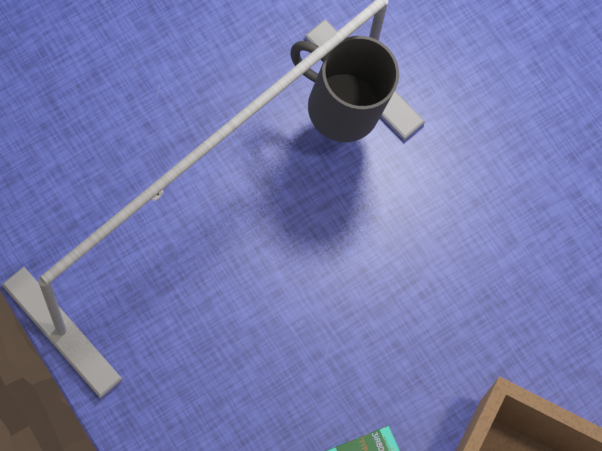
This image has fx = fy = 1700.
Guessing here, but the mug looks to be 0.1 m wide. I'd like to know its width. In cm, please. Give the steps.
Distance from the camera: about 168.4 cm
Opposite edges: (325, 55), (378, 120)
Apparent size = sqrt((378 - 325)^2 + (120 - 55)^2) = 84 px
Actual size = distance from the camera * apparent size / focal length = 168.4 * 84 / 1700 = 8.3 cm
